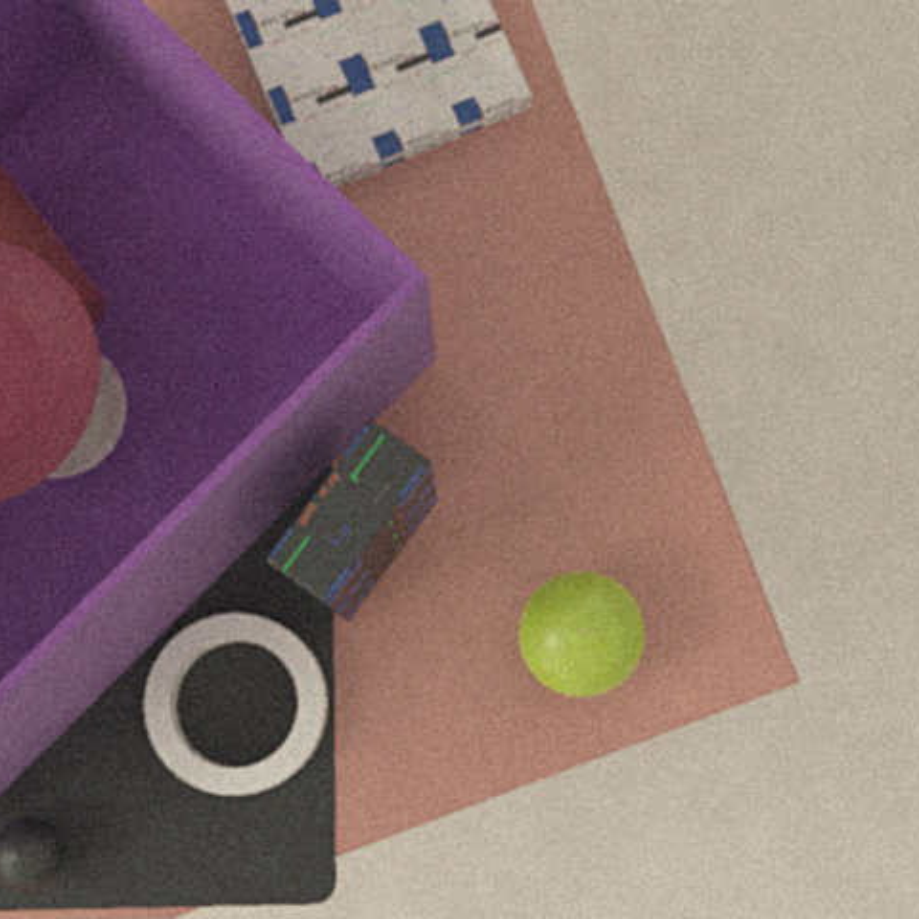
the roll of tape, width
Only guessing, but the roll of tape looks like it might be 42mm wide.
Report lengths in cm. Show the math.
Depth: about 115.0 cm
Edges: (146, 704), (326, 704)
Span in pixels = 326 - 146 = 180 px
Focal length: about 1950 px
Real span = depth * span in pixels / focal length = 115.0 * 180 / 1950 = 10.6 cm
